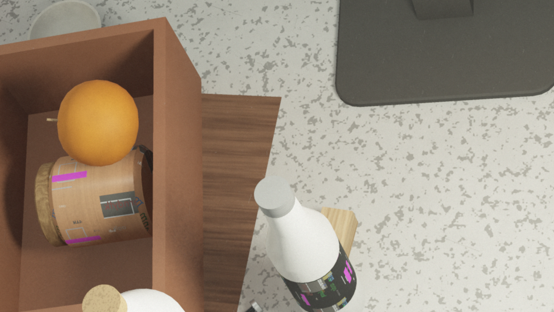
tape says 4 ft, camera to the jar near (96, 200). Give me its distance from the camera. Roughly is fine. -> 4 ft.
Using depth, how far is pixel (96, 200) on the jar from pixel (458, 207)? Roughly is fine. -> 1 ft.
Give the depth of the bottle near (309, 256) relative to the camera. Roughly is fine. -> 4 ft.
